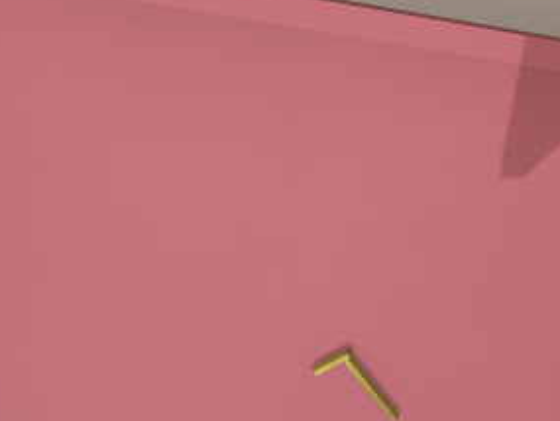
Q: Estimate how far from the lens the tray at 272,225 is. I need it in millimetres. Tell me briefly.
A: Around 179 millimetres.
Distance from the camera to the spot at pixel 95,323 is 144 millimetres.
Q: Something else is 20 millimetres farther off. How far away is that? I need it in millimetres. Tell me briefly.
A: Going by the figure you gave, it's 164 millimetres.
